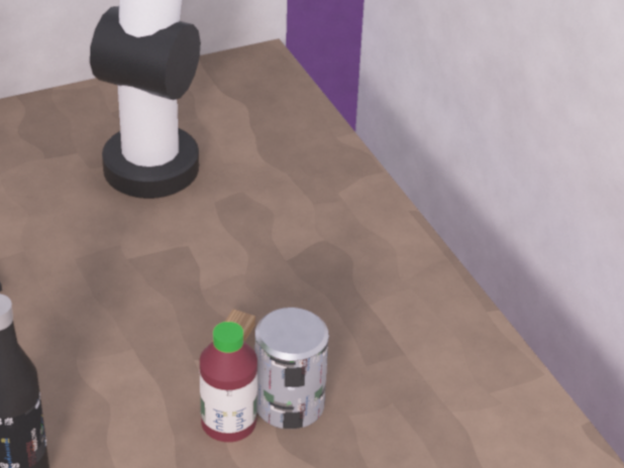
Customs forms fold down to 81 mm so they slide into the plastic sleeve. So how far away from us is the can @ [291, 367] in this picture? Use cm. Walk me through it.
Physical span ≈ 12.6 cm
Endpoints: (291, 308), (291, 429)
Span in pixels = 429 - 308 = 121 px
Focal length ≈ 1290 px
Depth = focal length * physical span / span in pixels = 1290 * 12.6 / 121 = 134.3 cm
